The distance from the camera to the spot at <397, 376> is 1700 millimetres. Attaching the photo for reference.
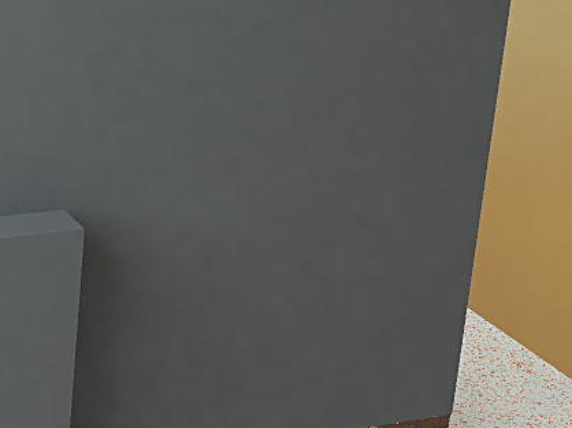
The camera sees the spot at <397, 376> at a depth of 1700 millimetres.
